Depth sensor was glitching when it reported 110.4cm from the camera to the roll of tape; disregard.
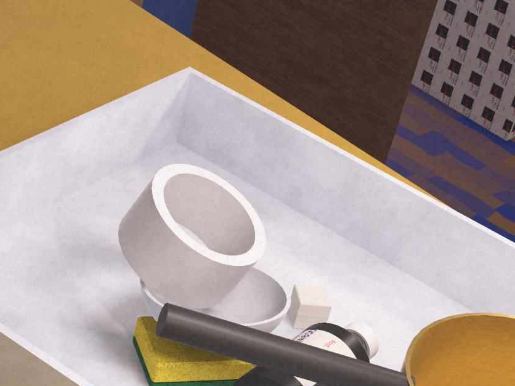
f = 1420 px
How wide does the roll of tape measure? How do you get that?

Distance ~ 99.2 cm
Edges: (140, 195), (243, 278)
Apparent size = sqrt((243 - 140)**2 + (278 - 195)**2) = 132 px
Actual size = distance * apparent size / focal length = 99.2 * 132 / 1420 = 9.2 cm
